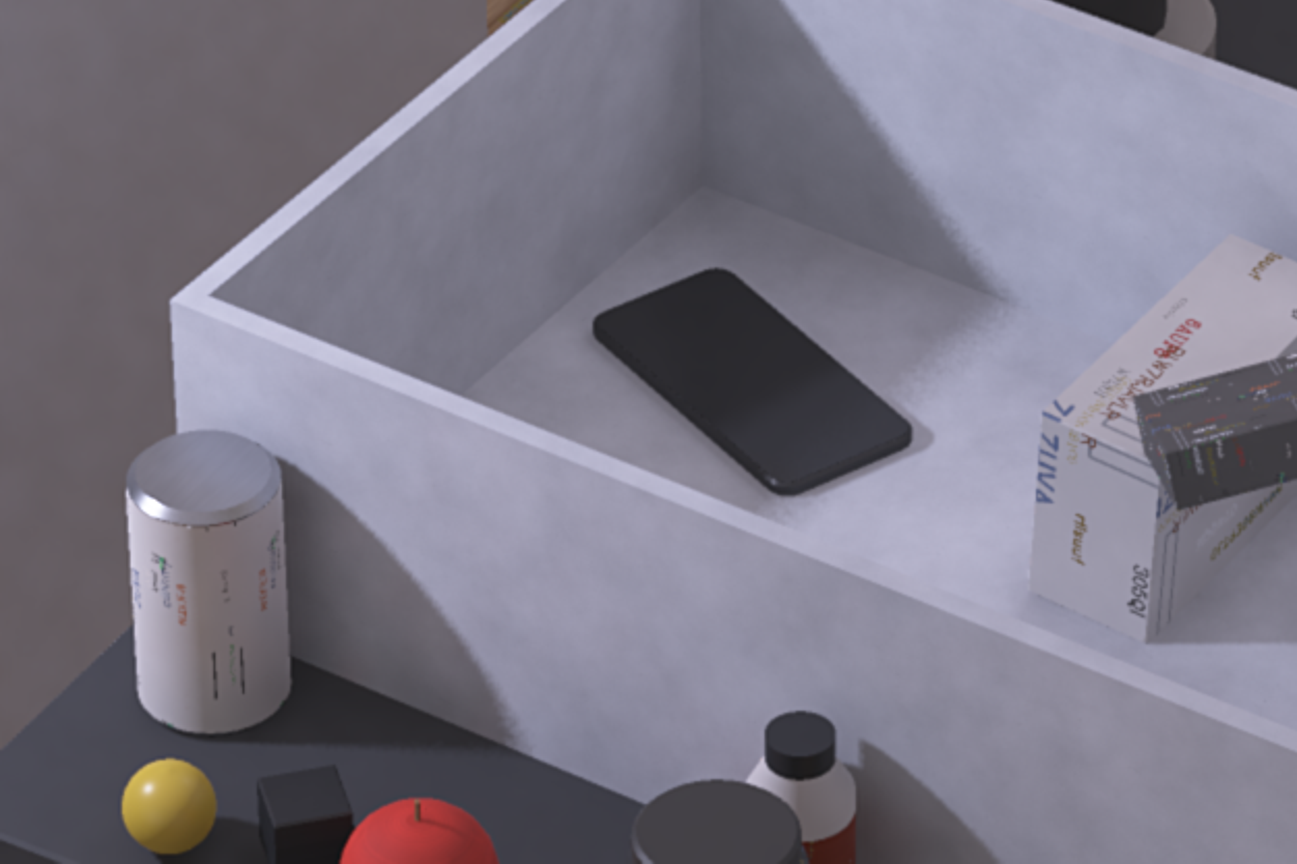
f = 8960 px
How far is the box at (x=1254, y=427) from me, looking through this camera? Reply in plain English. 12.5ft from the camera.
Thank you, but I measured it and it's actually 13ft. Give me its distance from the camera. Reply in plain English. That's 13ft.
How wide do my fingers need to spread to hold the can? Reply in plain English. 0.2ft wide.
